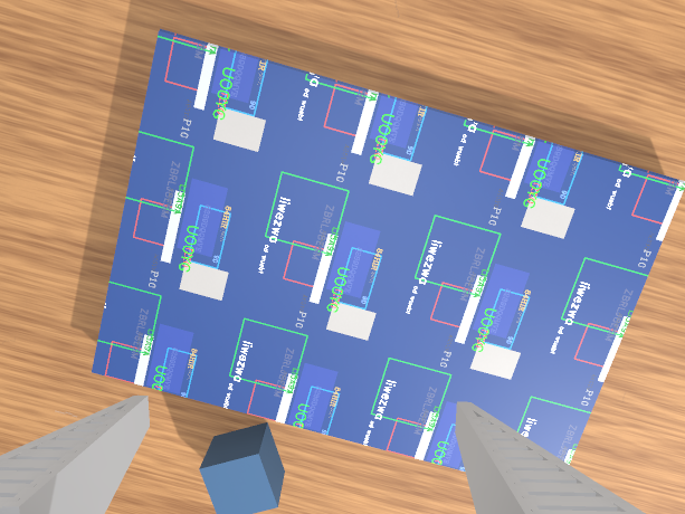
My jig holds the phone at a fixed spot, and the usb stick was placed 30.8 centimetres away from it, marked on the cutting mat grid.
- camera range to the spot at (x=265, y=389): 27.2 centimetres
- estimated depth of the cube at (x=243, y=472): 26.8 centimetres
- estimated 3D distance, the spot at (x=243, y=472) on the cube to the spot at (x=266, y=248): 10.6 centimetres
